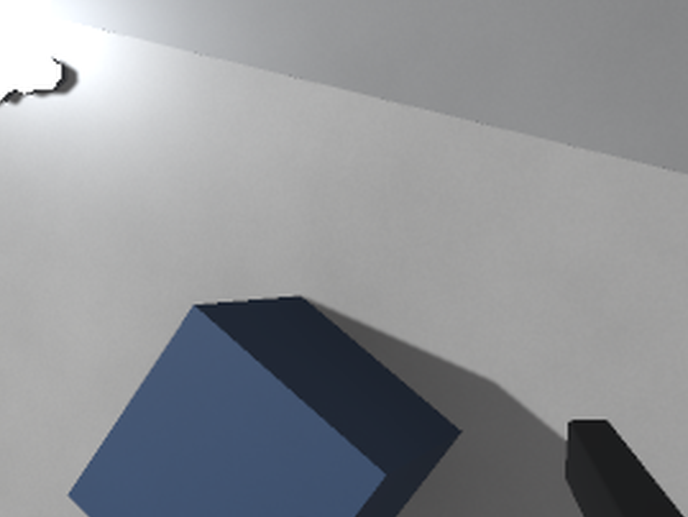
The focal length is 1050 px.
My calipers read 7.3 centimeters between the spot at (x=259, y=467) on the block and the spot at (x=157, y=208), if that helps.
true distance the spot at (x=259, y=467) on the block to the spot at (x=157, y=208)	7.3 centimeters
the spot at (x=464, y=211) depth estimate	19 centimeters
